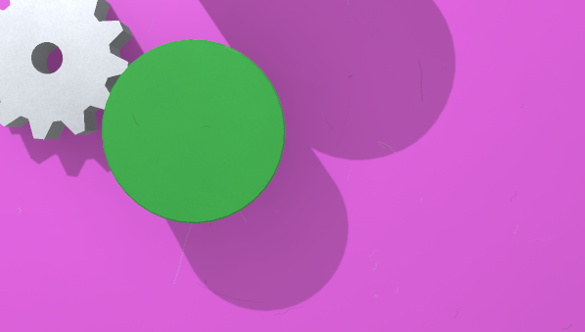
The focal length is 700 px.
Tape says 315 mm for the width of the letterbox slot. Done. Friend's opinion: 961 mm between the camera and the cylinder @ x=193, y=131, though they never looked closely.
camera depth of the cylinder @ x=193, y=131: 214 mm
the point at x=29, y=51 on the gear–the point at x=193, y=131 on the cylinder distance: 69 mm
